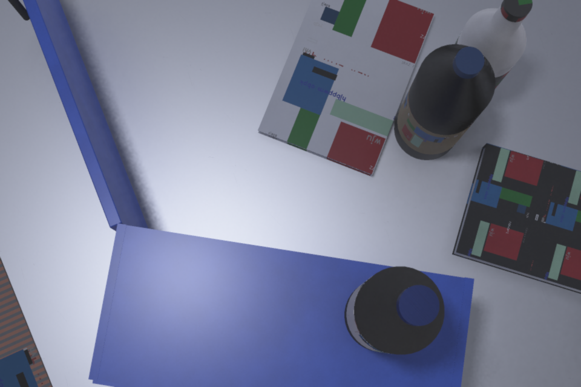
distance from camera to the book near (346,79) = 124.3 cm
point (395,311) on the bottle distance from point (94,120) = 55.8 cm
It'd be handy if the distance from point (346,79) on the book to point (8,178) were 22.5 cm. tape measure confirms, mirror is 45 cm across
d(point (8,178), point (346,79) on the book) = 48.1 cm
